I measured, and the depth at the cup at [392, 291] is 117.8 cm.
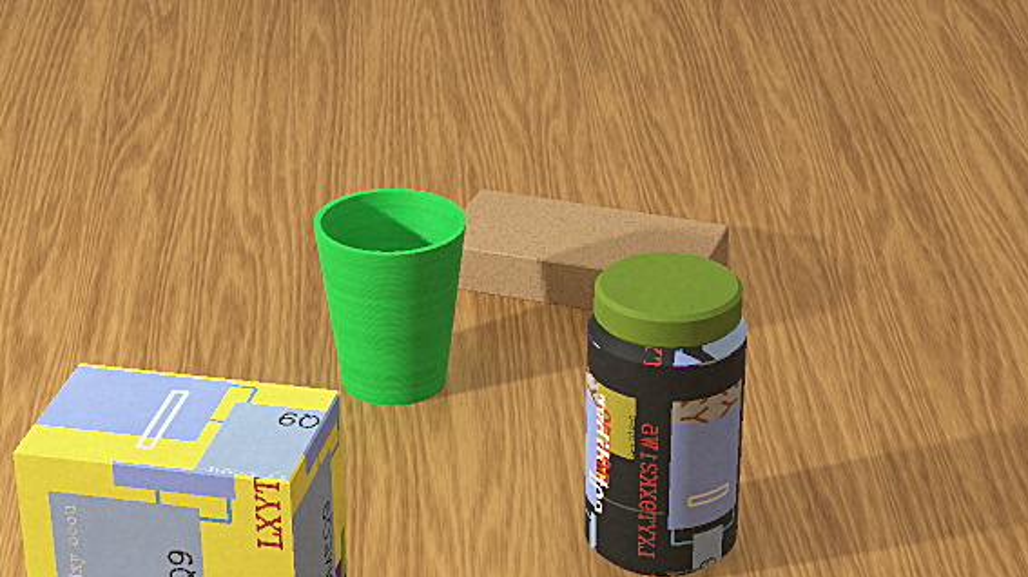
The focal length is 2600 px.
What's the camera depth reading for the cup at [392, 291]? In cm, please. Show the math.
Distance from the camera ≈ 117.8 cm (your figure)
Answer: 117.8 cm
